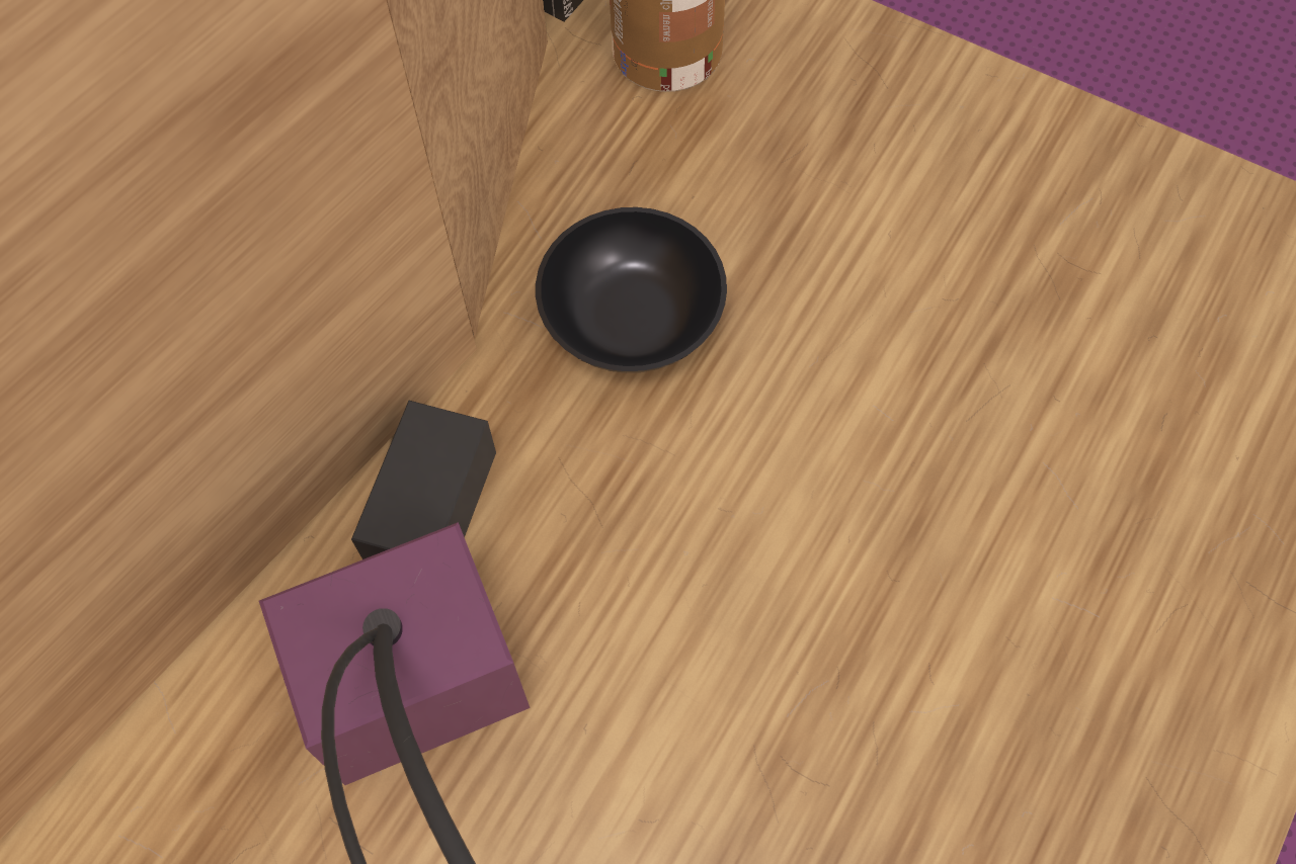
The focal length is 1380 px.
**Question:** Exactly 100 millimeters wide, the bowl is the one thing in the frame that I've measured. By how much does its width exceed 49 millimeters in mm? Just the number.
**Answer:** 51

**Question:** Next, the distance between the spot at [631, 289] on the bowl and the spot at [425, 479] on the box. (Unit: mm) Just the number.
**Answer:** 164

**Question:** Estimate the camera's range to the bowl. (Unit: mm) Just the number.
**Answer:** 749

